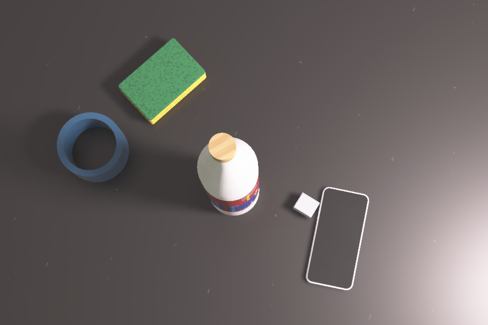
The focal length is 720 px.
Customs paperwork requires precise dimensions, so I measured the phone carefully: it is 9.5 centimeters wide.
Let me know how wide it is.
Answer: 9.5 centimeters
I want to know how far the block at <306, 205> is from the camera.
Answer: 145.3 centimeters
